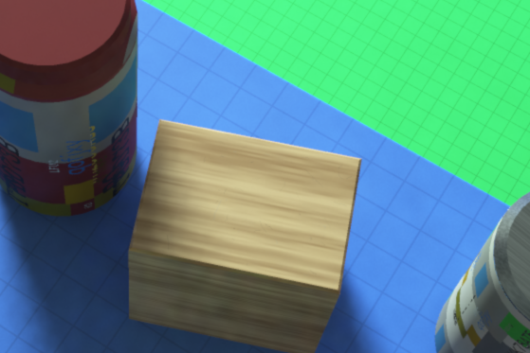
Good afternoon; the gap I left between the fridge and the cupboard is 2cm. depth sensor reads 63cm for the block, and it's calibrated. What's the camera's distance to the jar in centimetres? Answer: ~60cm
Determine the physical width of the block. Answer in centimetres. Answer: ~10cm
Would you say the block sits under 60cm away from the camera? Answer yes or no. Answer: no
